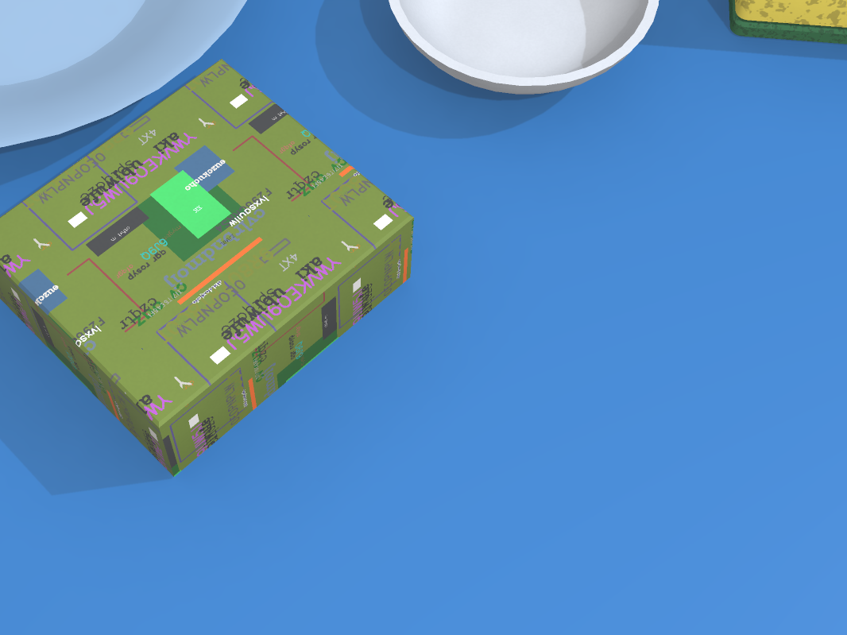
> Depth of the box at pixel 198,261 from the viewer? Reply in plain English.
Estimated at 33 cm.
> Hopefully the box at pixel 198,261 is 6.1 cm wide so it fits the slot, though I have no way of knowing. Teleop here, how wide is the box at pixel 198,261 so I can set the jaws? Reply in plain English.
That'd be about 8.9 cm.
